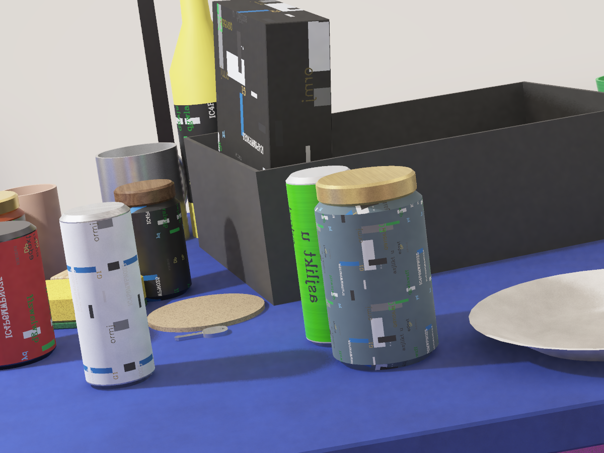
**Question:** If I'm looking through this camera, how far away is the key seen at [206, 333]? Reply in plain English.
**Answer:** I'd estimate 114.2 centimetres.

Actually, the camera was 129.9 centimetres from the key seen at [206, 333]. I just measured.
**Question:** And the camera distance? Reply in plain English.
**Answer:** According to the information above, 129.9 centimetres.

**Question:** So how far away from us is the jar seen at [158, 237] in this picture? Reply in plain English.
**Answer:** 144.3 centimetres from the camera.

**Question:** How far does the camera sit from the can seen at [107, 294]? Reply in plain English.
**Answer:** 115.8 centimetres.

